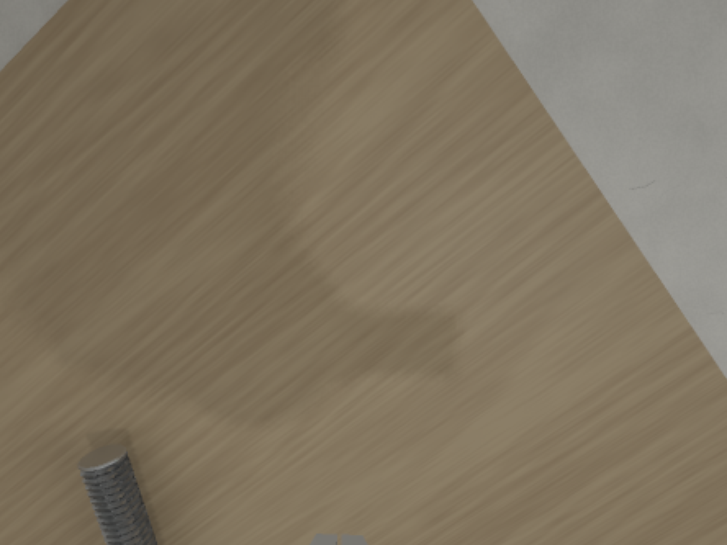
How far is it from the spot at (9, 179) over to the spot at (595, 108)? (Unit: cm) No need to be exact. Close to 18 centimetres.
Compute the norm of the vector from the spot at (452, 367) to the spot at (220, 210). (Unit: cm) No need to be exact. About 9 centimetres, straight-line.
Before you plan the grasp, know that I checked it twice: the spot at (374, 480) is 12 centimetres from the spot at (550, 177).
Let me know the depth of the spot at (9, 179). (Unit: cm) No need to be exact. That's 18 centimetres.
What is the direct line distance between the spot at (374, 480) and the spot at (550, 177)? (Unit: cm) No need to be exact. According to the information above, 12 centimetres.
